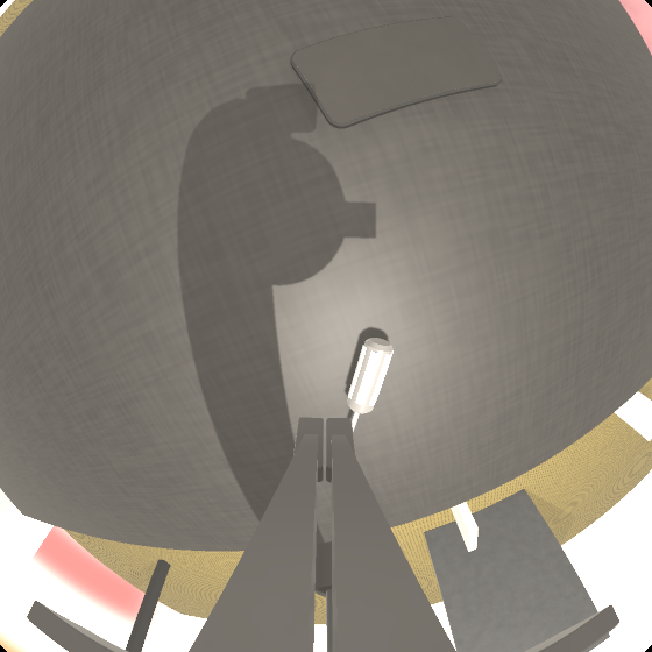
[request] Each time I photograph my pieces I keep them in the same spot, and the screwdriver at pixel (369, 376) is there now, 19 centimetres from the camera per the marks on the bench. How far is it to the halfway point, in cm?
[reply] It works out to 9.5 centimeters.
